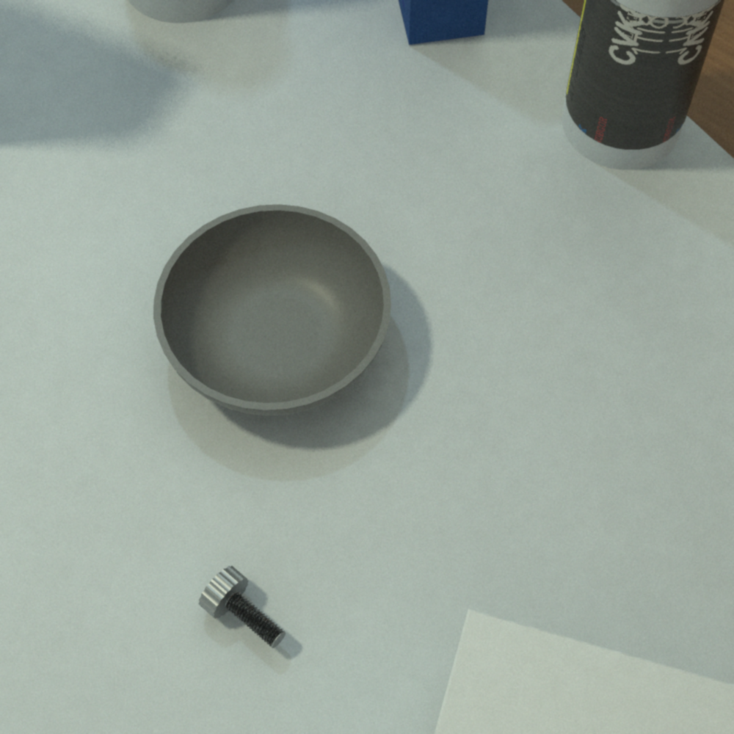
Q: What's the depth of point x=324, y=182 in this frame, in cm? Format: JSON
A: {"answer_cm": 61.5}
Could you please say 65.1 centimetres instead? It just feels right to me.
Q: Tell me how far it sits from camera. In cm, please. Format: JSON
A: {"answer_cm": 61.5}
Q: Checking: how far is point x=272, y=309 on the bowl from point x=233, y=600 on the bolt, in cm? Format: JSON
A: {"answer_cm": 13.2}
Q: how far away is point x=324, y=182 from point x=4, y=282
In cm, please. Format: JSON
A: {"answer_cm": 14.7}
